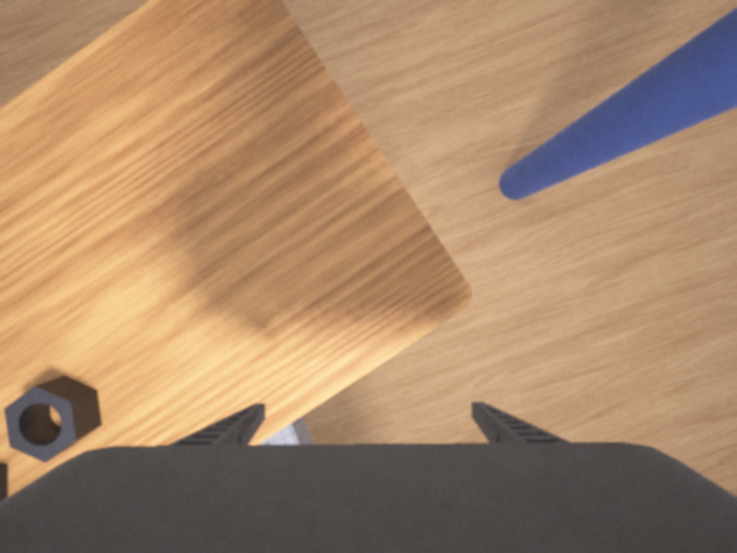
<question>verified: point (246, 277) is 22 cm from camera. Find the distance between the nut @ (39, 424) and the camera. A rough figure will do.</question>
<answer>22 cm</answer>
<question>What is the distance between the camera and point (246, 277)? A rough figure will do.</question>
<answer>22 cm</answer>
